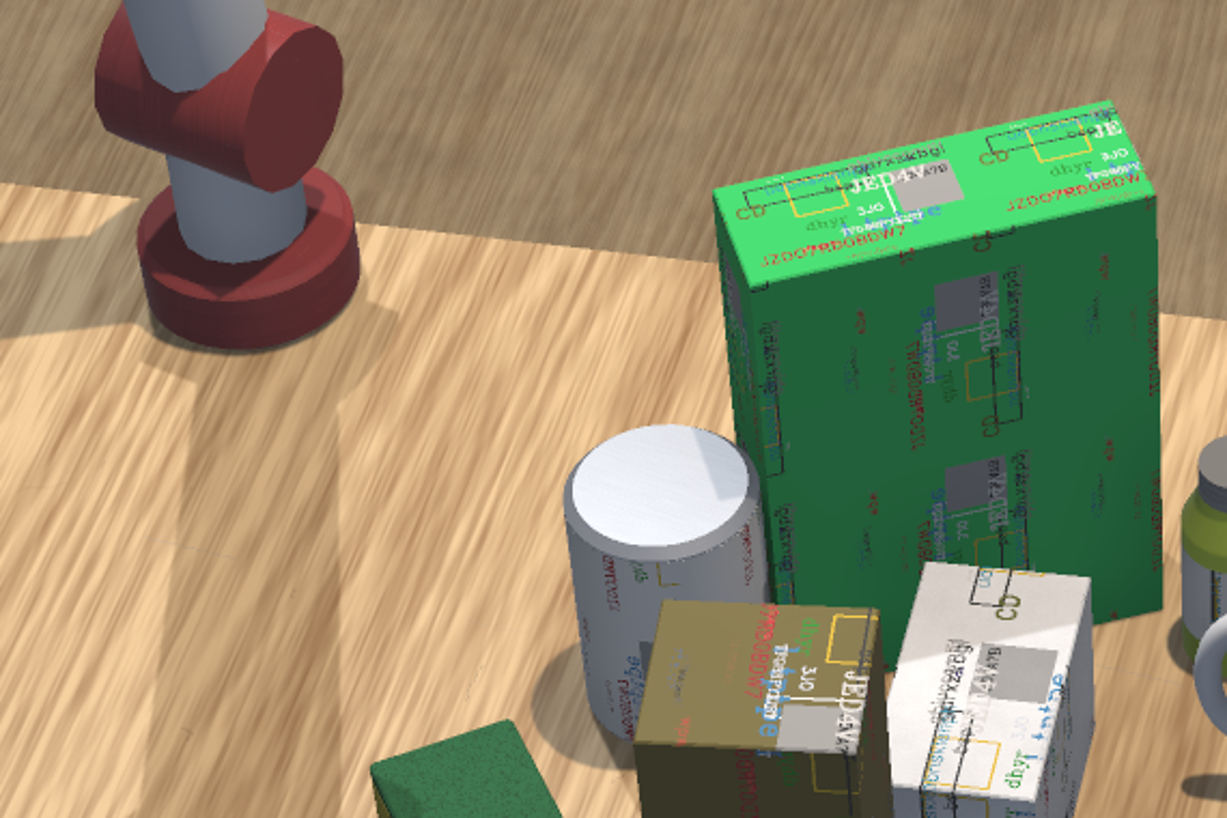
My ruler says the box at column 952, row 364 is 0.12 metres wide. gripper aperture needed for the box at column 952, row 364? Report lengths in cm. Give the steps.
Real size = 12.0 cm (your figure)
No estimate is needed, so the answer is 12.0 cm.
